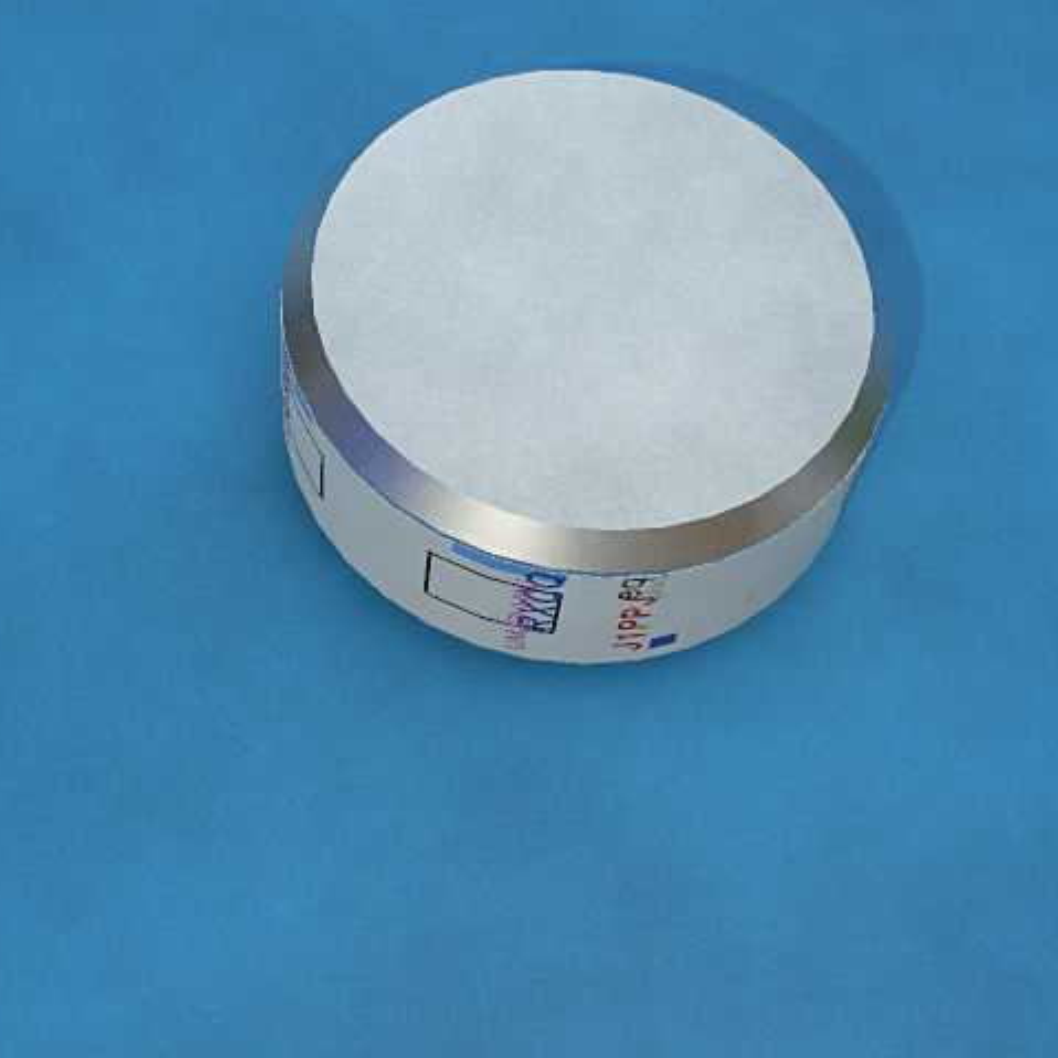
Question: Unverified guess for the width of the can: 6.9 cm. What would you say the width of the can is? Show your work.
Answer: Distance ~ 27.5 cm
Opposite edges: (283, 367), (891, 367)
Size in pixels = 891 - 283 = 608 px
Focal length ~ 2050 px
Real size = distance * size in pixels / focal length = 27.5 * 608 / 2050 = 8.2 cm
